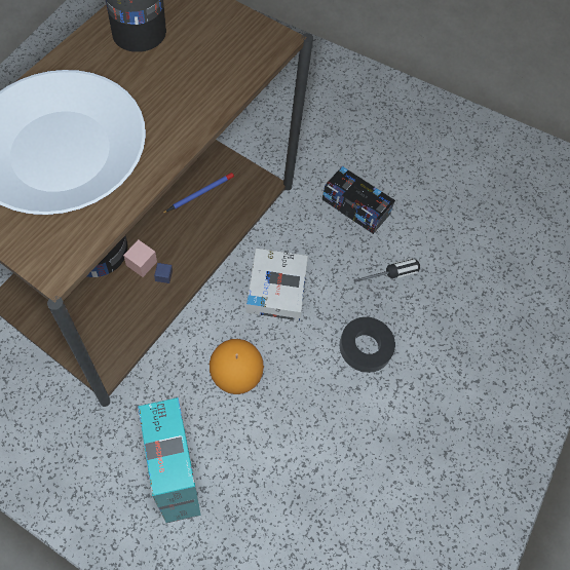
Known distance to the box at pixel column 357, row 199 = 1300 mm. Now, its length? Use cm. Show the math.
Distance ≈ 130.0 cm, as given
Opposite edges: (329, 180), (385, 218)
Span in pixels = √((385 − 329)² + (218 − 180)²) = 68 px
Focal length ≈ 710 px
Real span = distance × span in pixels ÷ focal length = 130.0 × 68 ÷ 710 = 12.5 cm
